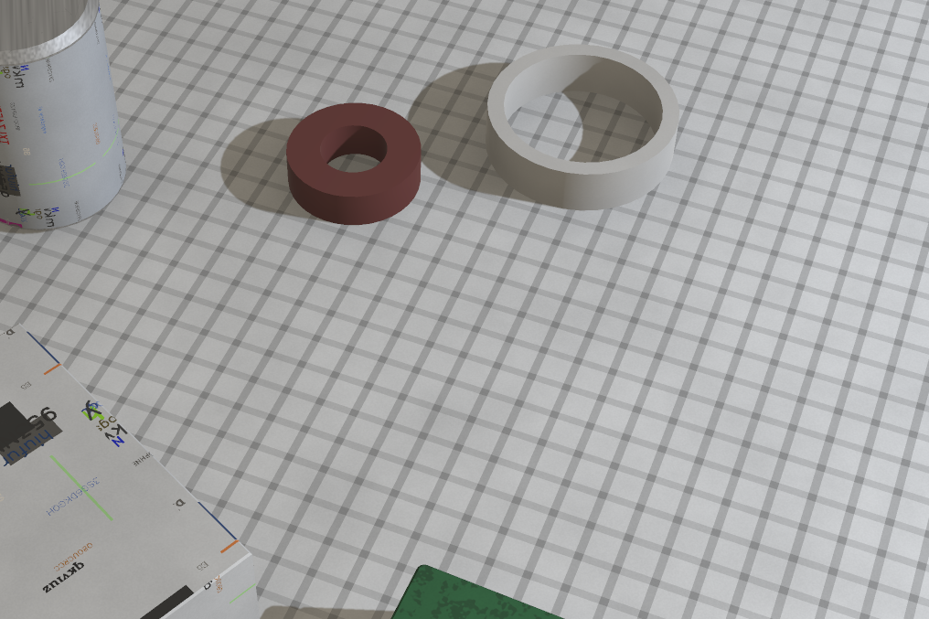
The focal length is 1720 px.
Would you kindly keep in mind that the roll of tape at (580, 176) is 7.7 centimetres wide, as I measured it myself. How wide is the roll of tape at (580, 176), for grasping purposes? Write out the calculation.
Physical size ≈ 7.7 cm (your figure)
There's nothing to calculate: the width is 7.7 cm.
